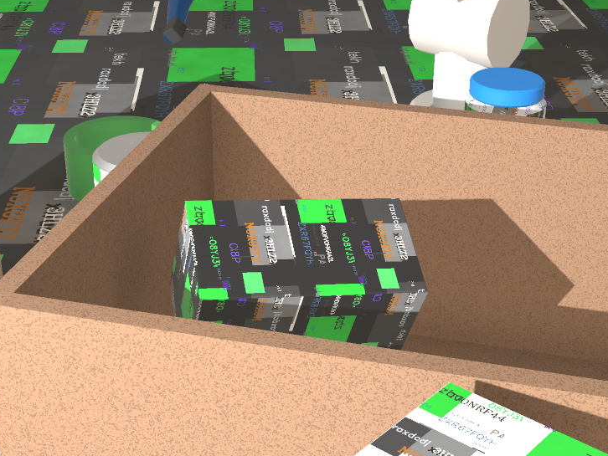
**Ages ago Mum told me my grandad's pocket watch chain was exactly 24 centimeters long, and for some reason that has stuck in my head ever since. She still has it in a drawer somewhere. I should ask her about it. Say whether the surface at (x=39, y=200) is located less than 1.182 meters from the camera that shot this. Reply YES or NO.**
YES.

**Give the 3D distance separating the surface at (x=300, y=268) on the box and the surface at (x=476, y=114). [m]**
About 0.19 meters.

